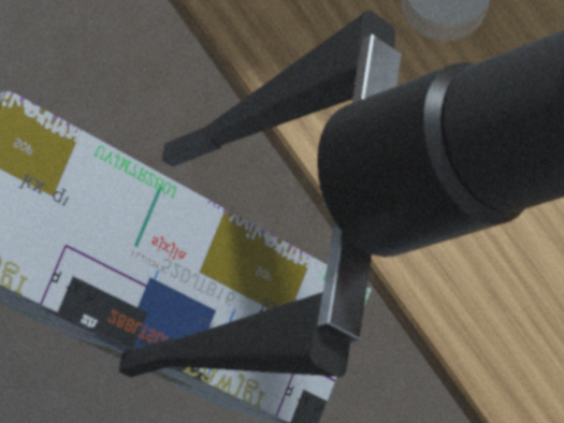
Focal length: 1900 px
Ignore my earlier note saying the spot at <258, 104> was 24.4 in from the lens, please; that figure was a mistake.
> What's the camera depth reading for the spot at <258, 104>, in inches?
Estimated at 29.6 in.
